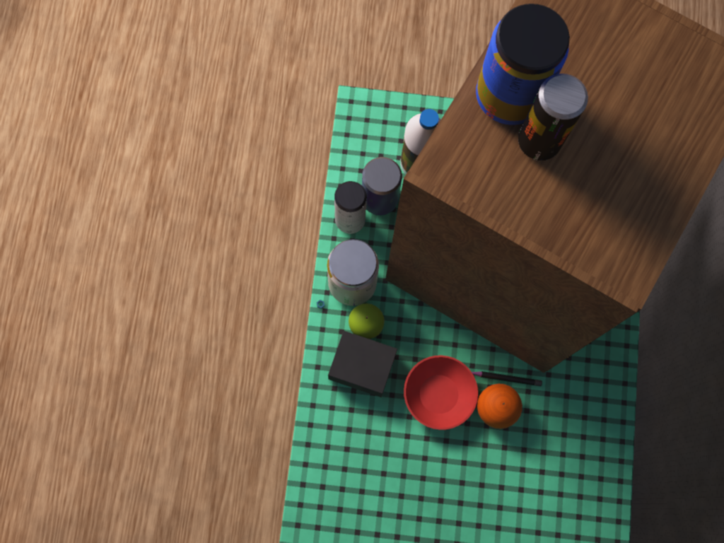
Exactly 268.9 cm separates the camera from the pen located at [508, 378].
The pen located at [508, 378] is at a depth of 268.9 cm.
